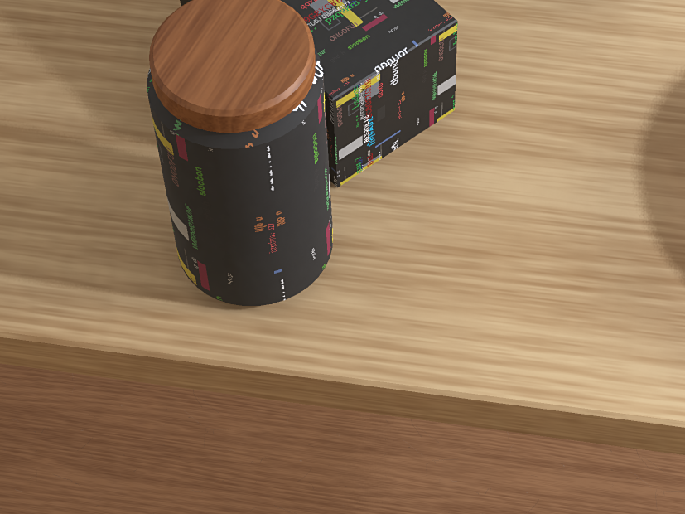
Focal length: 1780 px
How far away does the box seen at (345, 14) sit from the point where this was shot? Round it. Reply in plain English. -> It's about 88 centimetres away.
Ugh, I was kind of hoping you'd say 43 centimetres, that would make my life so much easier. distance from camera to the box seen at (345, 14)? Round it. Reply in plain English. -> Somewhere near 88 centimetres.
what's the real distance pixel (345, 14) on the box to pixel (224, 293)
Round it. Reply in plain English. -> roughly 15 centimetres
